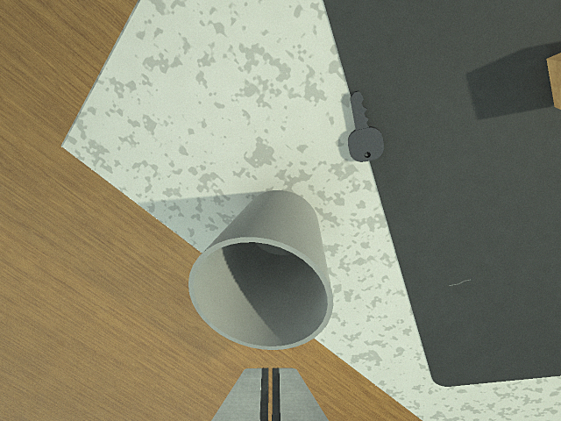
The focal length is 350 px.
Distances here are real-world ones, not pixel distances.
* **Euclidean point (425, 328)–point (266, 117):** 21 cm.
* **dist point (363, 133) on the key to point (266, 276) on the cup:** 11.7 cm.
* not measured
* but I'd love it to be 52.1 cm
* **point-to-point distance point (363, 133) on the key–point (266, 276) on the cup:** 11.7 cm.
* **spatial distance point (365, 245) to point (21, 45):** 124.2 cm.
